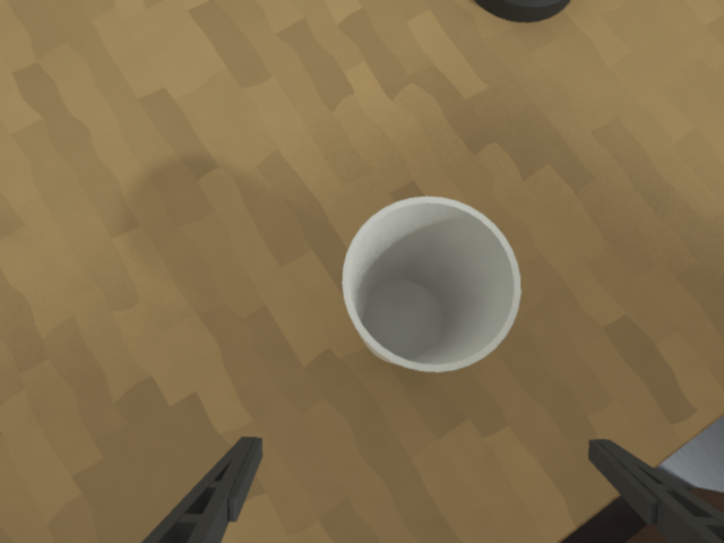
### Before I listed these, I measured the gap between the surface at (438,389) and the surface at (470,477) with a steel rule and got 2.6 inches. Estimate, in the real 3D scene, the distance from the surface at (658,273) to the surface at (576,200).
3.4 inches.

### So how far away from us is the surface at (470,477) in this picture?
16.5 inches.

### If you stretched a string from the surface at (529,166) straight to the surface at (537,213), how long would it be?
1.6 inches.

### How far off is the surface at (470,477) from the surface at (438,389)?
2.6 inches.

